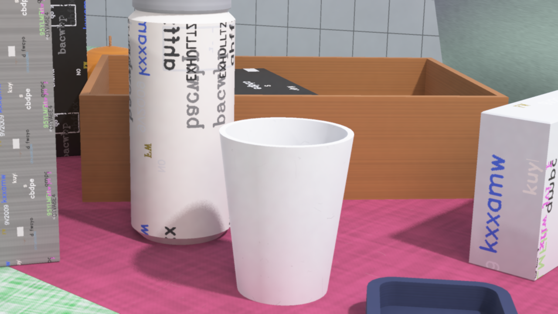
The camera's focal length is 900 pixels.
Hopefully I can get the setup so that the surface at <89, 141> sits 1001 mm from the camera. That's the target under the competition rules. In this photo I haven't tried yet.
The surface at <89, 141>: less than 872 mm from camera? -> Yes
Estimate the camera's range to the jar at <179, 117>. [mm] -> About 521 mm
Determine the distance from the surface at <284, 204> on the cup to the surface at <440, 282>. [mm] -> About 89 mm
